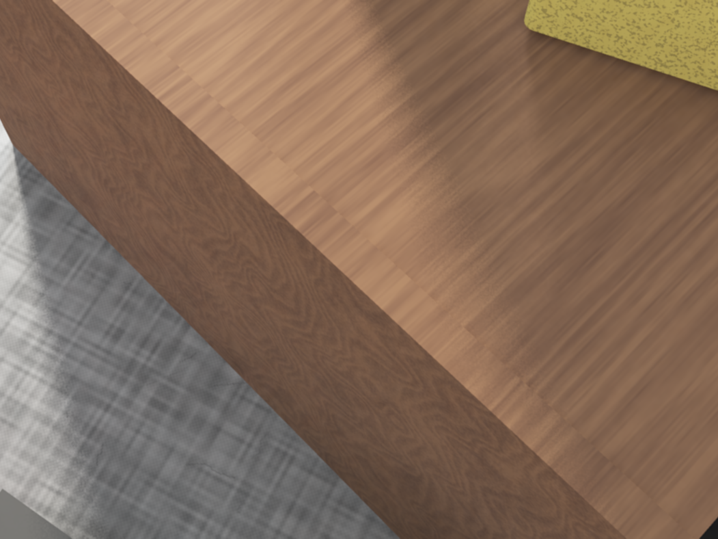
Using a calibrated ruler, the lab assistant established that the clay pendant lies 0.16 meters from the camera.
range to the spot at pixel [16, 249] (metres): 0.43
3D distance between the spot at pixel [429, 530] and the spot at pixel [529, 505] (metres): 0.1
